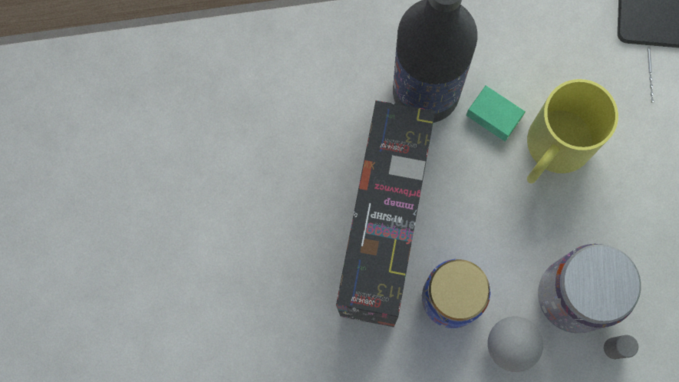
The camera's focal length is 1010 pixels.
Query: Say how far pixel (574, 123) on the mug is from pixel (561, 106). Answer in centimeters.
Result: 2.9cm
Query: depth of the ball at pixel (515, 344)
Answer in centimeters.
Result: 102cm
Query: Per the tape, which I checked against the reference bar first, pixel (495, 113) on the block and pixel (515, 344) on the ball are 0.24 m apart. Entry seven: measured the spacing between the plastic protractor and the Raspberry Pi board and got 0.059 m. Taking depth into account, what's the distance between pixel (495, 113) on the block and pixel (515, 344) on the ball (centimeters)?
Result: 24cm
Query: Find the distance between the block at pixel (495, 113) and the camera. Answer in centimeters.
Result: 105cm
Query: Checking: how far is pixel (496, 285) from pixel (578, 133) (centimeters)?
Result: 18.4cm
